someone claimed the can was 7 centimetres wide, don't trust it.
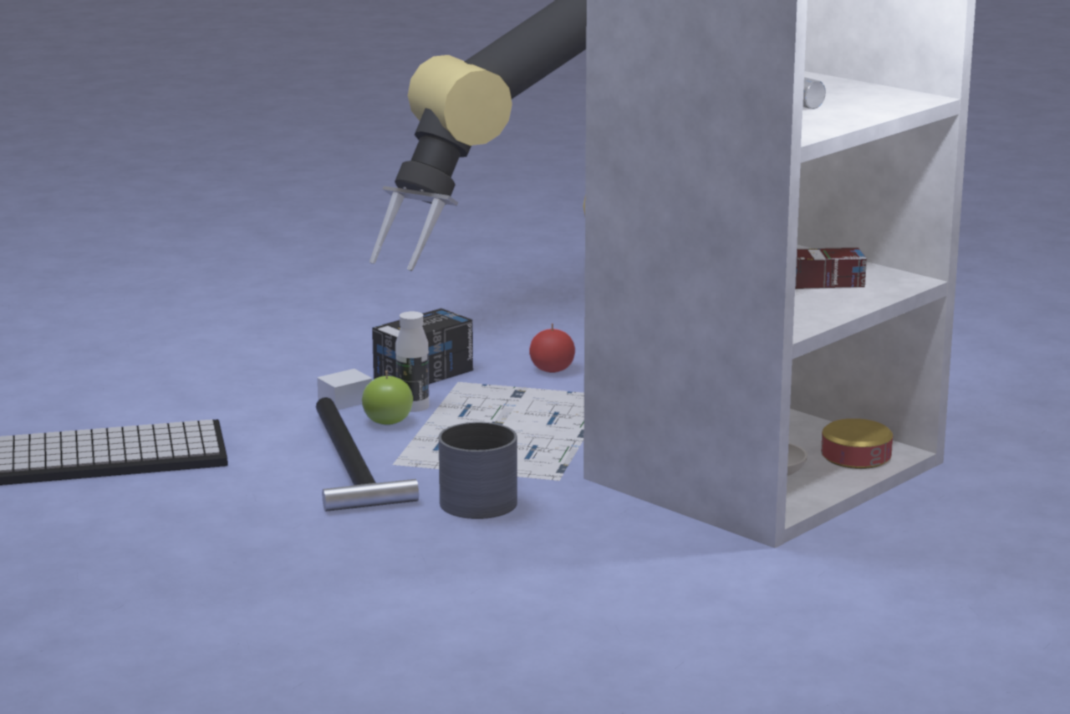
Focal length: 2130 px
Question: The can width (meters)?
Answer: 0.08 m

